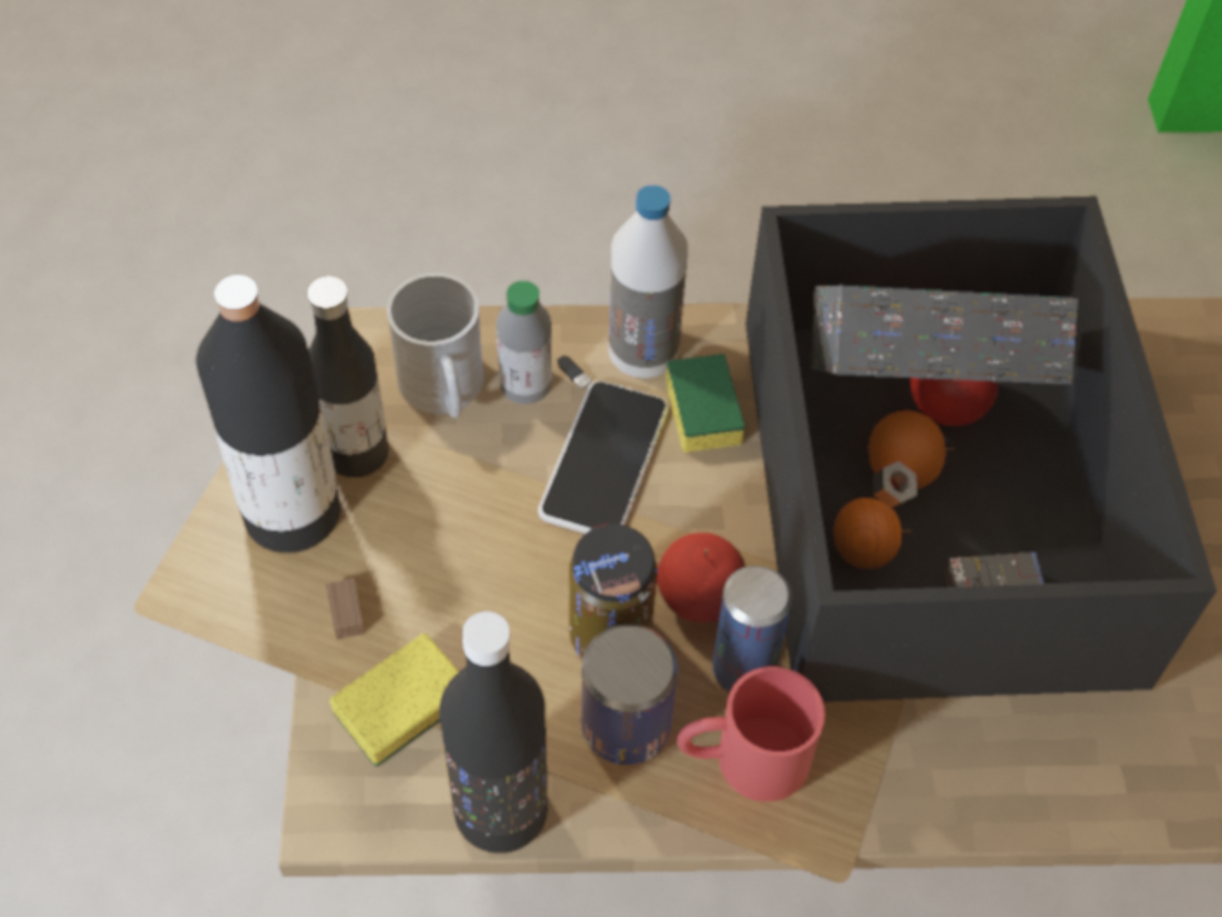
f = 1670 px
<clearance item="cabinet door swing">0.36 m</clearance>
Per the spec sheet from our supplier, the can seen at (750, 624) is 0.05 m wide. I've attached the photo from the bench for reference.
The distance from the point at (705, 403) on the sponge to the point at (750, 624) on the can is 0.29 m.
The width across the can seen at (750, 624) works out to 0.05 m.
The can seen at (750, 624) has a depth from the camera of 1.25 m.
